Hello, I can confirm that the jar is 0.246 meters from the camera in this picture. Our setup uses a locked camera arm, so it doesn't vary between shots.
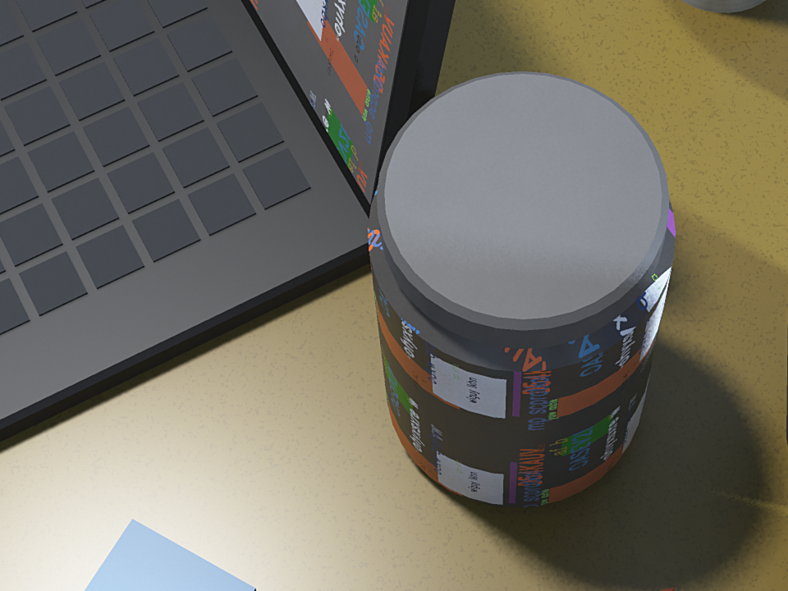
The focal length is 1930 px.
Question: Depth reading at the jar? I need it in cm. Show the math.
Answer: Distance = 24.6 cm (as stated)
There's nothing to calculate: the depth is 24.6 cm.
